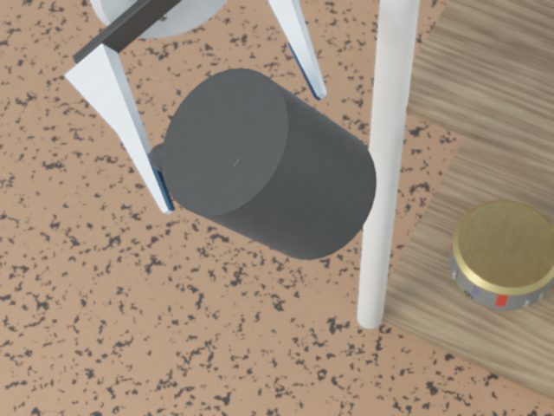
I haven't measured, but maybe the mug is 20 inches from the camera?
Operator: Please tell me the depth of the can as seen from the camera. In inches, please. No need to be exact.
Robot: Approximately 34 inches.
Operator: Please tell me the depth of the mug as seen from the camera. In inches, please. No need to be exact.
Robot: Approximately 19 inches.
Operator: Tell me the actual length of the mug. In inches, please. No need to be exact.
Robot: Approximately 4 inches.
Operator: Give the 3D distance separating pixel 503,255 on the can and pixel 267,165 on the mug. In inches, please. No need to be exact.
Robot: Approximately 17 inches.
